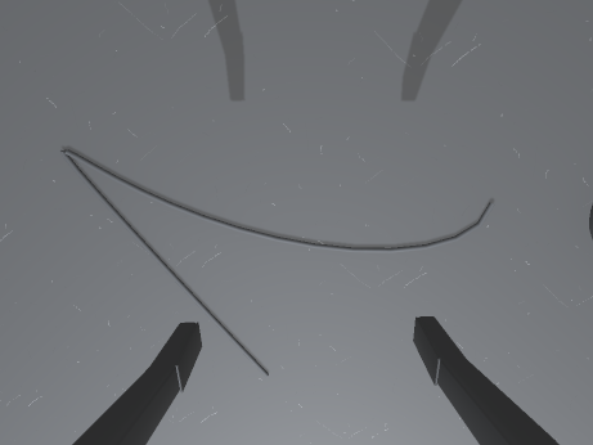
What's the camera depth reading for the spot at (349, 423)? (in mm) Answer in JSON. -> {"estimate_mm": 319}
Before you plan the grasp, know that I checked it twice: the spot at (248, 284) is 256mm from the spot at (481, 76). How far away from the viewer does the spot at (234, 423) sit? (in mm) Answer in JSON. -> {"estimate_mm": 357}
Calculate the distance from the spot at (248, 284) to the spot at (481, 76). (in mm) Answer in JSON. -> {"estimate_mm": 256}
